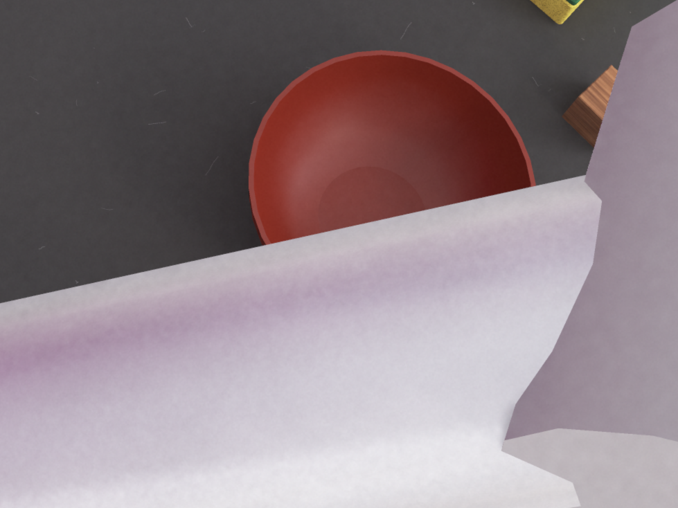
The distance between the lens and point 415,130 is 1030 mm.
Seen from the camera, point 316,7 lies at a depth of 1062 mm.
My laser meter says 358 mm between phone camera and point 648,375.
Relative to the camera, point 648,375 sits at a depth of 358 mm.
